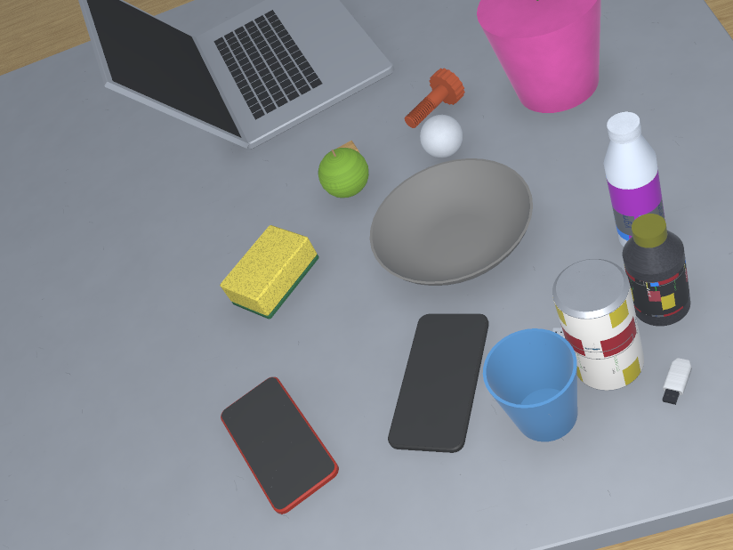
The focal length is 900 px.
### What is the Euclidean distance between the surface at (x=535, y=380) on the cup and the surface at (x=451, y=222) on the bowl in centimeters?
26 cm

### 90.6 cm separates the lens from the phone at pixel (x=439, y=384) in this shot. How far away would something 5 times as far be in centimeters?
453 cm

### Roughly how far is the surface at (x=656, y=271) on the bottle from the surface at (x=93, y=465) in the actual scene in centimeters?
63.4 cm

